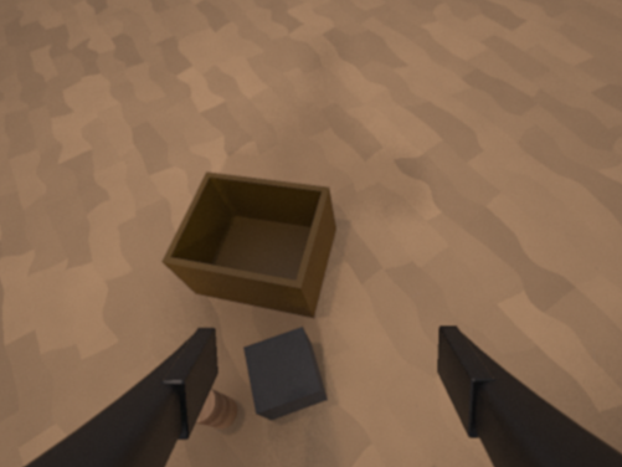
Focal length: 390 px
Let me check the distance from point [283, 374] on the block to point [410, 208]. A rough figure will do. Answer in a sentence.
The direct distance between point [283, 374] on the block and point [410, 208] works out to 0.16 meters.

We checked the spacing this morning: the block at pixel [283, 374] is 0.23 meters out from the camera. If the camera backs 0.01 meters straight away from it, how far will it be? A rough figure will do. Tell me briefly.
It works out to 0.24 meters.

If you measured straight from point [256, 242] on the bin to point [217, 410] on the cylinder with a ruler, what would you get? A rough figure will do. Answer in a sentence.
The segment joining point [256, 242] on the bin and point [217, 410] on the cylinder has a length of 0.13 meters.

